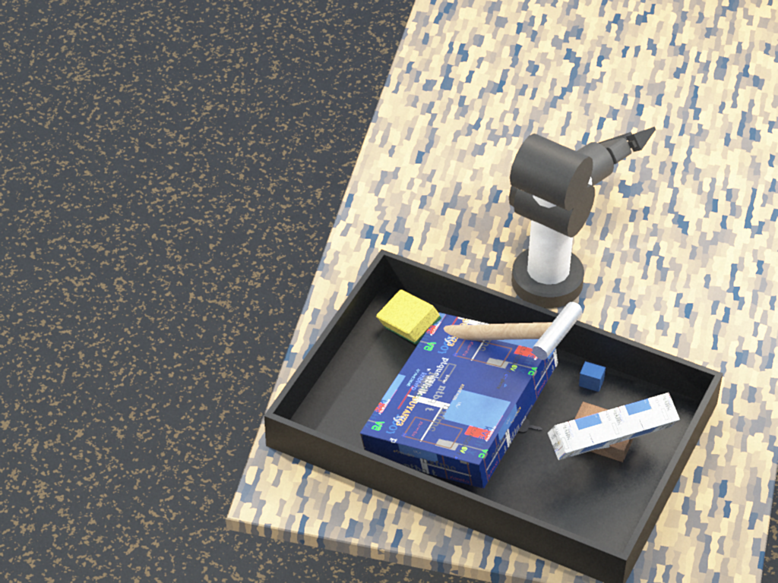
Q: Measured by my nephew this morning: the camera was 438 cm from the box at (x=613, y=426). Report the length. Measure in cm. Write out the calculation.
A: Depth: about 438.0 cm (your figure)
Opposite edges: (552, 444), (674, 408)
Size in the image = sqrt((674 - 552)^2 + (444 - 408)^2) = 127 px
Focal length: about 2060 px
True size = depth * size in the image / focal length = 438.0 * 127 / 2060 = 27.0 cm
